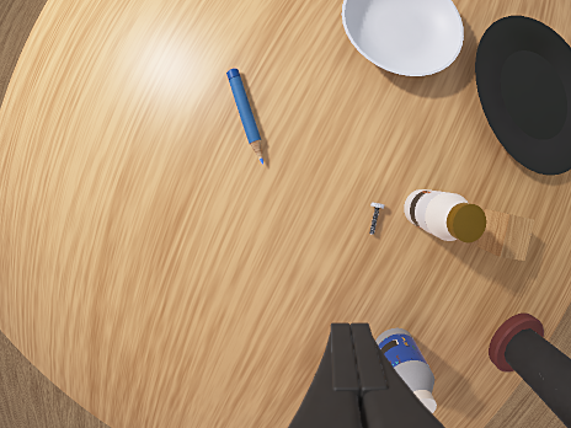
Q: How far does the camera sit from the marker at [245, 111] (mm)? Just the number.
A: 309
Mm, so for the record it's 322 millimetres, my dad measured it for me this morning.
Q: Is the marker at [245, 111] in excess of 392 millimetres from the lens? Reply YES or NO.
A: NO
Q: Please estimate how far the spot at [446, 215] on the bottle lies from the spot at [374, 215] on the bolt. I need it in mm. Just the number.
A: 106
